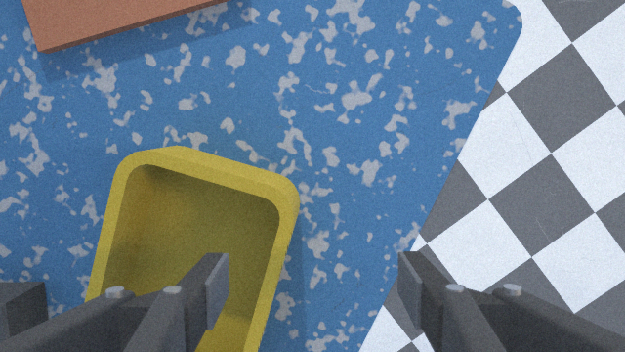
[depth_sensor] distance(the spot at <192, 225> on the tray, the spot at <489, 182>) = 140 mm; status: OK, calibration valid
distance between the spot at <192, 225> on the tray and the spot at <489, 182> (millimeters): 140
